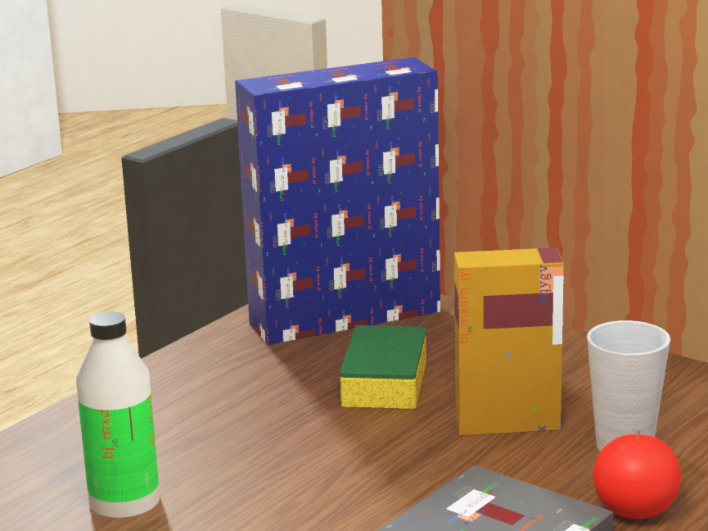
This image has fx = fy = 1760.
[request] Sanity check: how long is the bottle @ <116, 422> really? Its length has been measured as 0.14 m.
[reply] That's given as 0.14 m.
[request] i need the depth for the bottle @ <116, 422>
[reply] It's 1.14 m away.
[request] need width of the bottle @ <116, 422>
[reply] 0.05 m wide.
